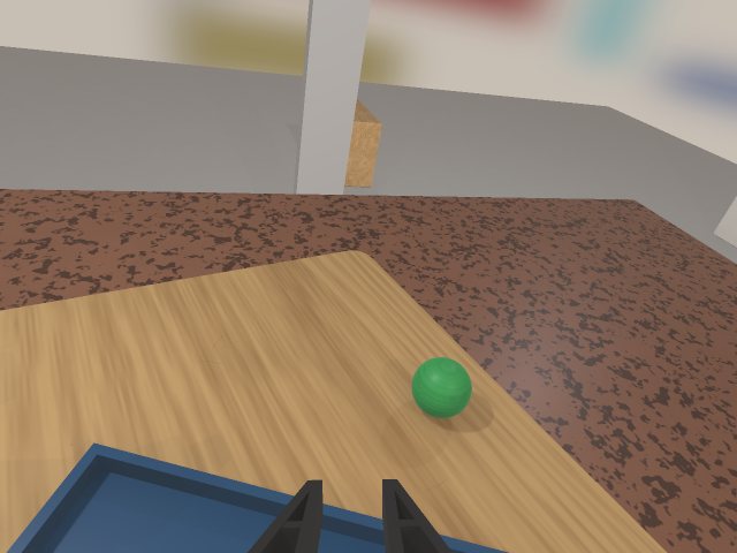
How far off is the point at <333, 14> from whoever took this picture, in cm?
137.7 centimeters.

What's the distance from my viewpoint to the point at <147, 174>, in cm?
The point at <147, 174> sits about 225.3 centimeters away.

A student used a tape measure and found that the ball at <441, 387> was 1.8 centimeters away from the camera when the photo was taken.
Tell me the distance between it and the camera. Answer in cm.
It looks closer to 30.5 centimeters, so I'd double-check that 1.8 centimeters.

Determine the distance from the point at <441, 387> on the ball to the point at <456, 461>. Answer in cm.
Somewhere around 4.6 centimeters.

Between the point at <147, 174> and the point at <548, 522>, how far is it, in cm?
Approximately 235.3 centimeters.

